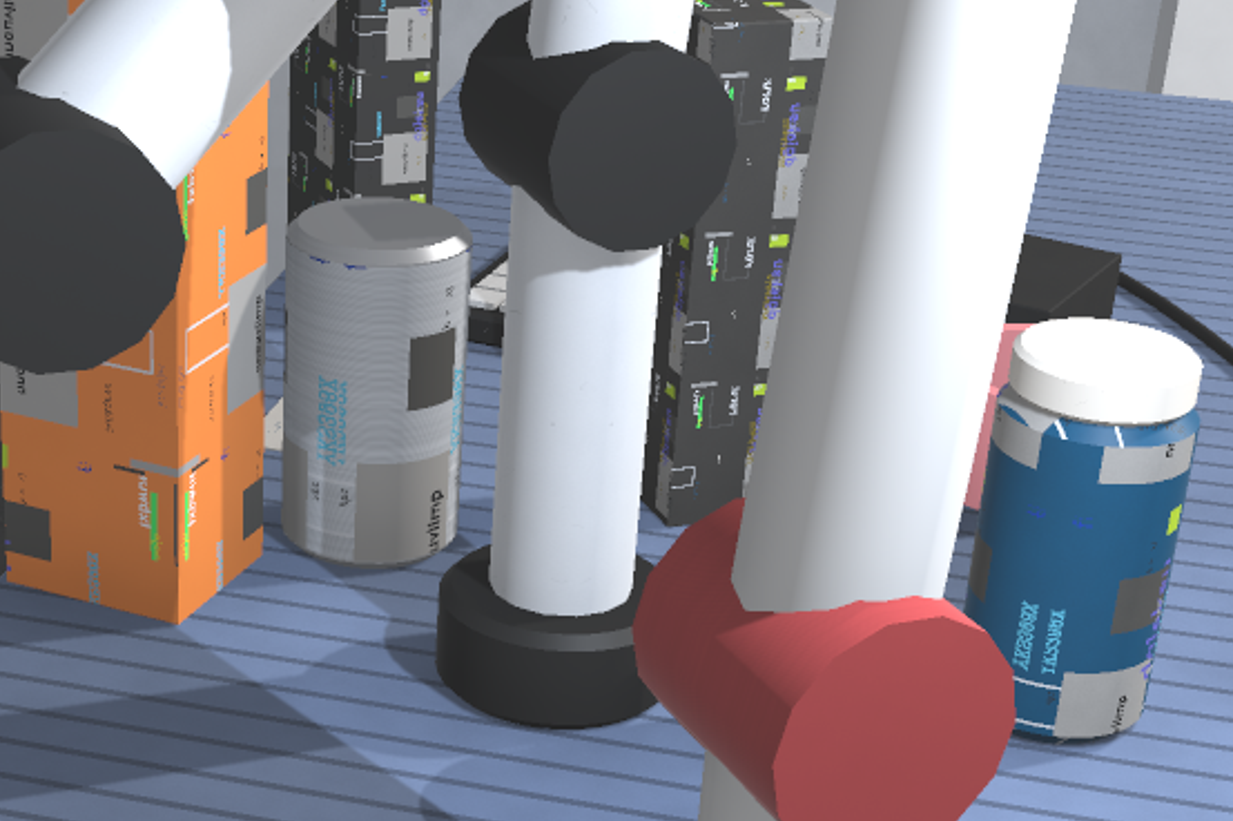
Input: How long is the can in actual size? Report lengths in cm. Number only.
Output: 13.3
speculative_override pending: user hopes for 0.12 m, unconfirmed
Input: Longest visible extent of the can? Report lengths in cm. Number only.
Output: 13.3
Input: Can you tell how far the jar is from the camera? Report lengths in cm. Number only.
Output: 78.2
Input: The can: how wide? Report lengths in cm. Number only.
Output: 6.4
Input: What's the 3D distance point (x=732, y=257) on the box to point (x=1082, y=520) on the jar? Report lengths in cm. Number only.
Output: 19
